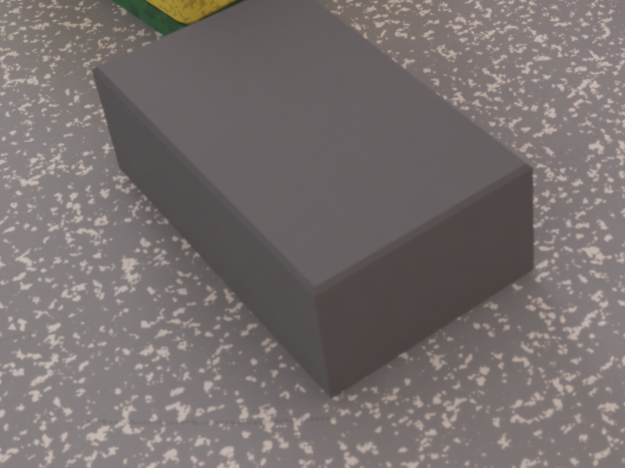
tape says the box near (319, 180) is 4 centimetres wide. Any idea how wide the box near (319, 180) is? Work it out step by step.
True size ≈ 4.0 cm, as given
Answer: 4.0 cm
